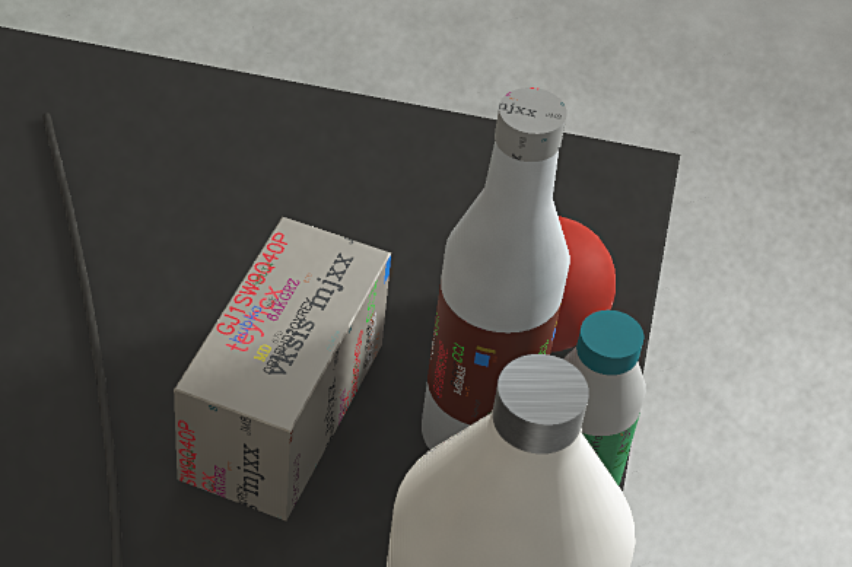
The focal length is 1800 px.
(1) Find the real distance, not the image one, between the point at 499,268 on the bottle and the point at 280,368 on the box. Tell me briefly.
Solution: approx 12.6 cm
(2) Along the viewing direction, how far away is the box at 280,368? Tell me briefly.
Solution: 89.9 cm or so.
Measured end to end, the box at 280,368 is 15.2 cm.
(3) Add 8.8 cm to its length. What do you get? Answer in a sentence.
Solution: It works out to 24 cm.
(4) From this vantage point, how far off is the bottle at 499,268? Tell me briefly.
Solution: Depth: 83.9 cm.
